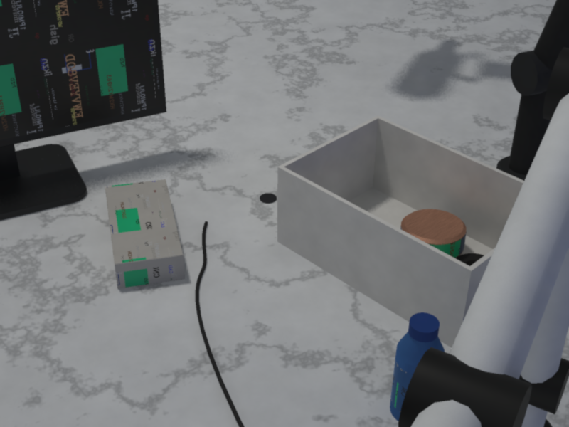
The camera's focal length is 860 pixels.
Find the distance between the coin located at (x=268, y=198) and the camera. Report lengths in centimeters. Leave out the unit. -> 125.9
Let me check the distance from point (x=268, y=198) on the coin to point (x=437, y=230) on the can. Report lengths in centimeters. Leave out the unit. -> 26.9
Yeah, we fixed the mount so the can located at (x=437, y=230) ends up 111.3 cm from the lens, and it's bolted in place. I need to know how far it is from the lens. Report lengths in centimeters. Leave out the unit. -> 111.3
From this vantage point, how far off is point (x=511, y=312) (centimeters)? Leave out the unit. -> 47.9
